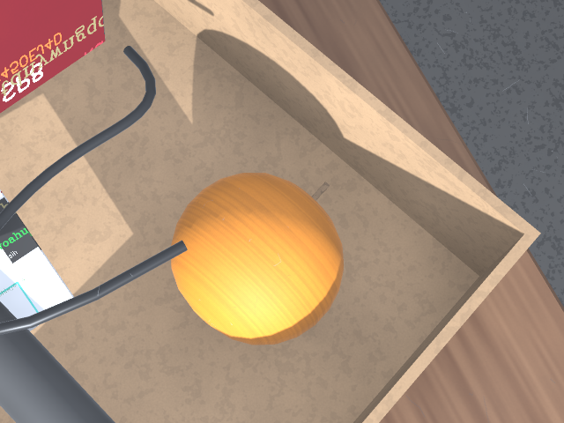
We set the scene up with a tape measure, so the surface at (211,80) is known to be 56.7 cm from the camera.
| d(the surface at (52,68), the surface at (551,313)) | 31.5 cm |
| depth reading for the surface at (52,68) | 47.1 cm |
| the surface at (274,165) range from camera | 55.2 cm |
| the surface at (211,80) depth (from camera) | 56.7 cm |
